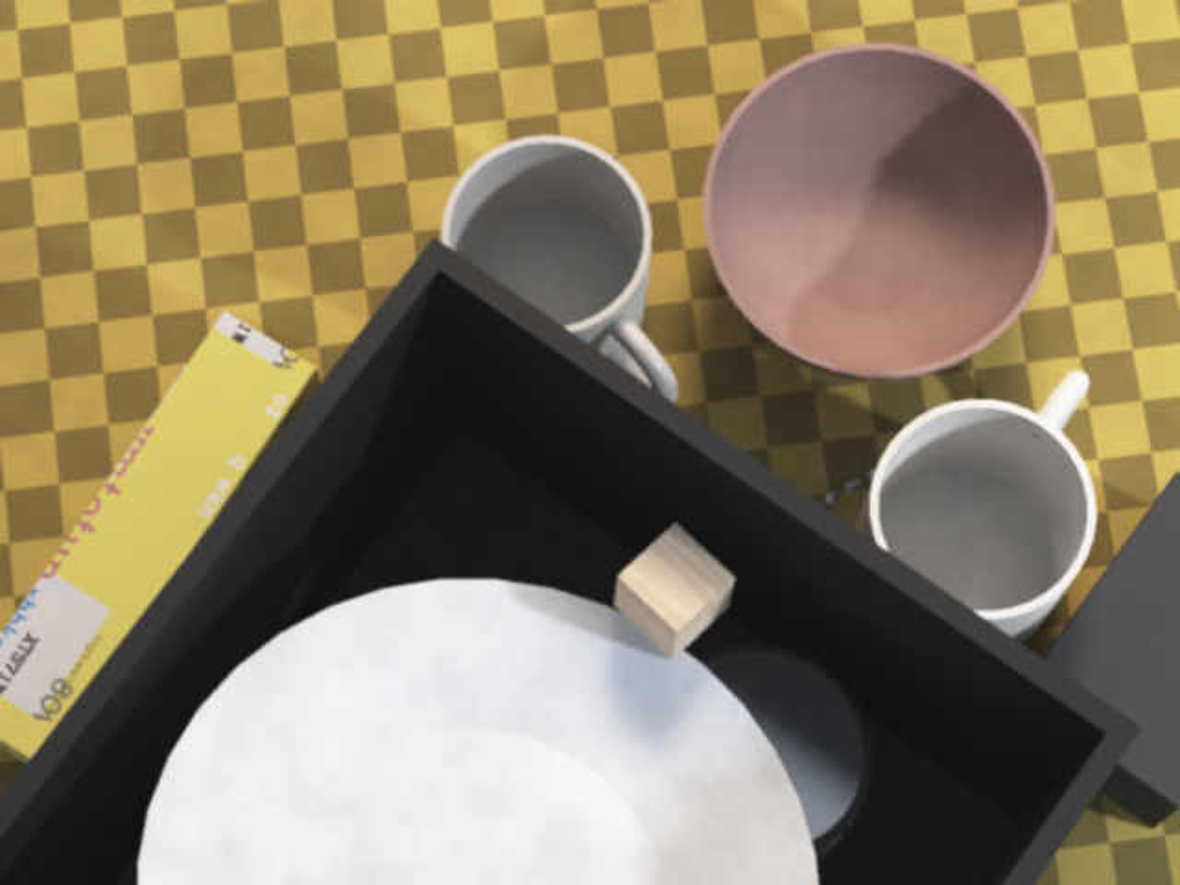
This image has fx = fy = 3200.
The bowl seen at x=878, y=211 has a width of 0.14 m.
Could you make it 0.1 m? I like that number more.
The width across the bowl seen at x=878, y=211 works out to 0.14 m.
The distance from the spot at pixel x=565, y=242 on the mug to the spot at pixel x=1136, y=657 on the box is 0.3 m.
